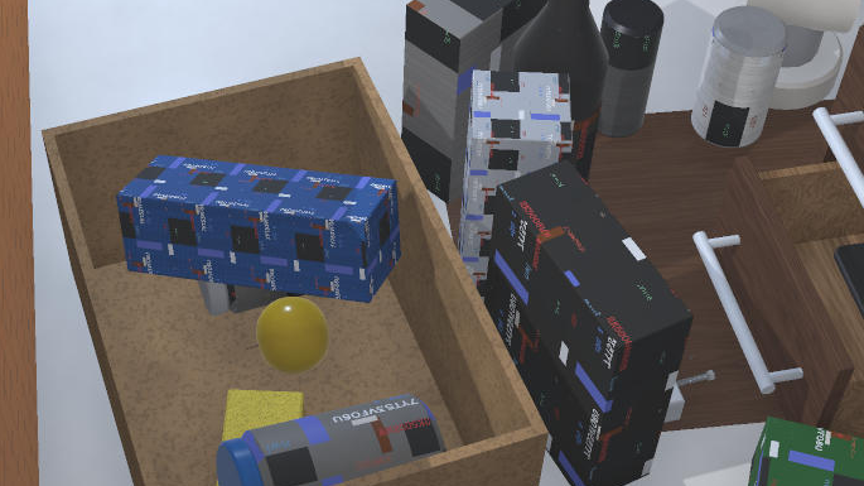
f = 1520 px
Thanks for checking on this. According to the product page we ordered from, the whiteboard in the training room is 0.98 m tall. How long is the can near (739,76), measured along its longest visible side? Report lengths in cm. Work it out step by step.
Distance: about 137.2 cm
Edges: (722, 145), (757, 7)
Size in pixels = sqrt((757 - 722)^2 + (145 - 7)^2) = 142 px
Real size = distance * size in pixels / focal length = 137.2 * 142 / 1520 = 12.8 cm
